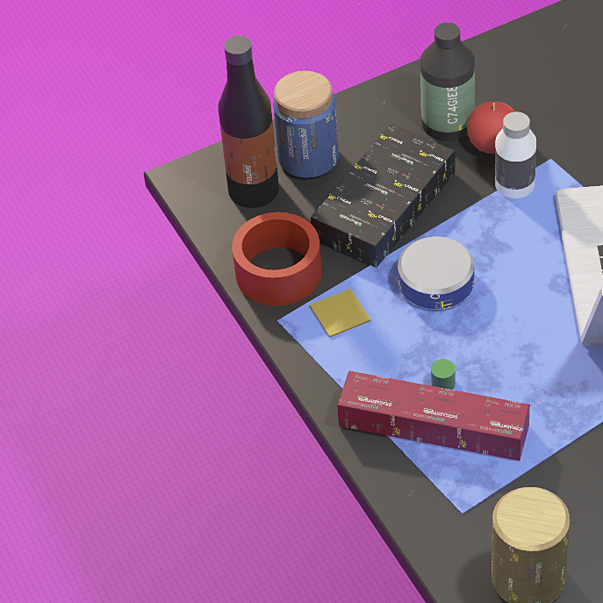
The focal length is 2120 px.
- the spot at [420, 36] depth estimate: 3.6 meters
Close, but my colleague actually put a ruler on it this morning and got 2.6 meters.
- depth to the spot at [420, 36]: 2.6 meters
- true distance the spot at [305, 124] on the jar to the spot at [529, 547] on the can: 0.5 meters
